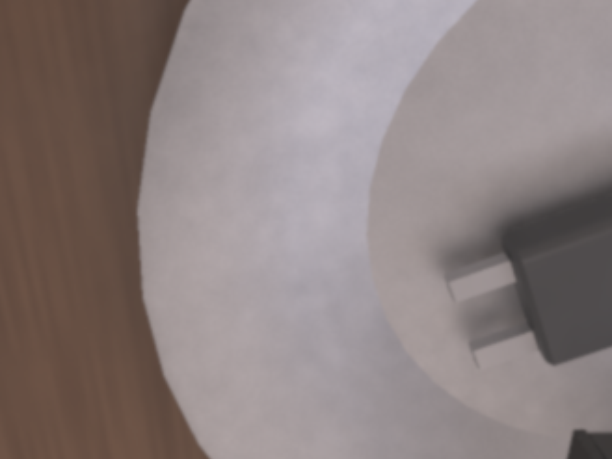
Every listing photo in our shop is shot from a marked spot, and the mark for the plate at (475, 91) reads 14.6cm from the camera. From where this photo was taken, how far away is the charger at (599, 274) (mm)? 154 mm
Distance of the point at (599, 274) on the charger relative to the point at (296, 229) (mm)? 57 mm
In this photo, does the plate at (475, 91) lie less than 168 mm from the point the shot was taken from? Yes
